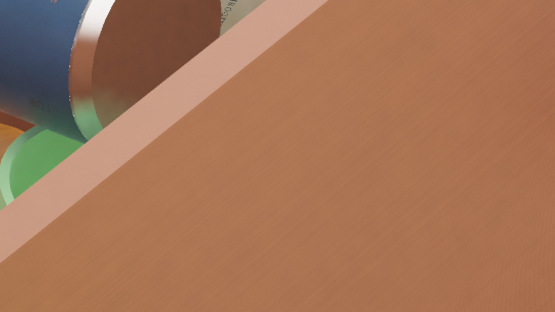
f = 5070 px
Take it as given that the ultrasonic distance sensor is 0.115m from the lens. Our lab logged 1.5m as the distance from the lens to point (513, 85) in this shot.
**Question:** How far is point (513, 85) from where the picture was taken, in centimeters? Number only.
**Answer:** 150

